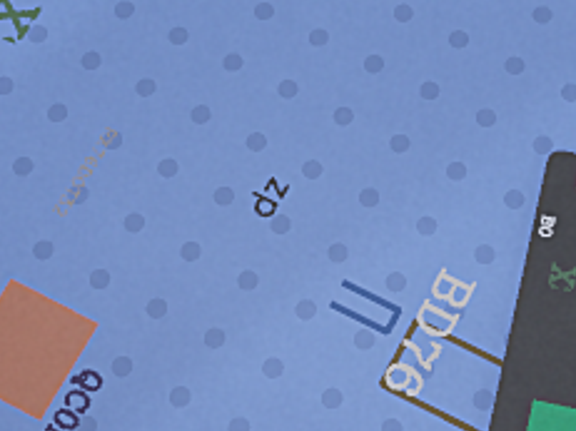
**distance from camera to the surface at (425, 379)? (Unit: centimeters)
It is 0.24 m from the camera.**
Depth: 24 centimeters.

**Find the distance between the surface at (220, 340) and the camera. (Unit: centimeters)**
The depth is 24.9 centimeters.

